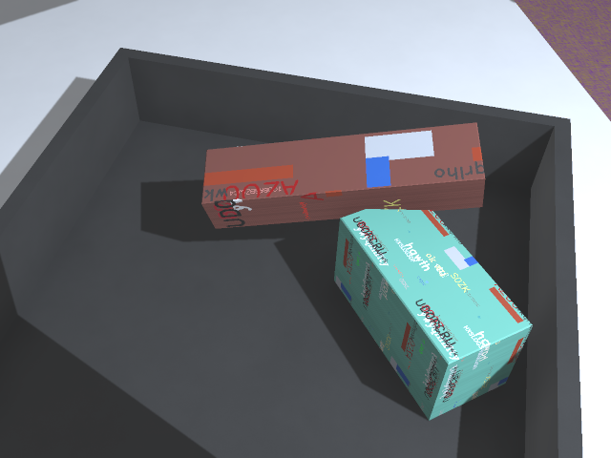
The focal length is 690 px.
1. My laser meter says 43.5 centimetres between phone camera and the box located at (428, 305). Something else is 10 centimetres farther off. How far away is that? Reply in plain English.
Going by the figure you gave, it's 53.5 centimetres.
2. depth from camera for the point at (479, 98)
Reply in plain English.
Relative to the camera, the point at (479, 98) sits at a depth of 70.6 centimetres.
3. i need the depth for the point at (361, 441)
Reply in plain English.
The point at (361, 441) has a depth from the camera of 44.9 centimetres.
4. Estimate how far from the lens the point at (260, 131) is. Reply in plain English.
The camera sees the point at (260, 131) at a depth of 63.6 centimetres.
